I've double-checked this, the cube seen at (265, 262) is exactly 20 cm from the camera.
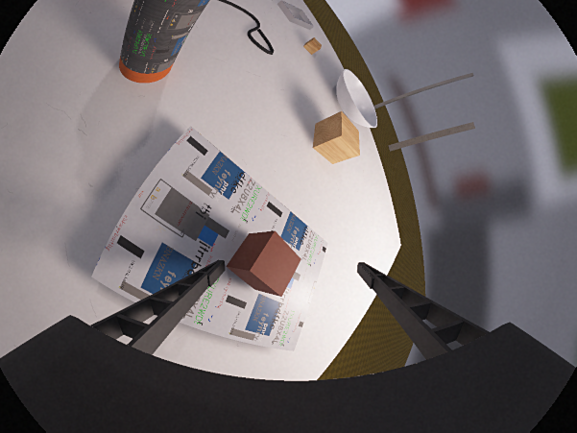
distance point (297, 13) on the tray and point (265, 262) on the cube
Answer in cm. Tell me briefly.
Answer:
86 cm
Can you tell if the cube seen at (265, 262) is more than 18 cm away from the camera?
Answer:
yes
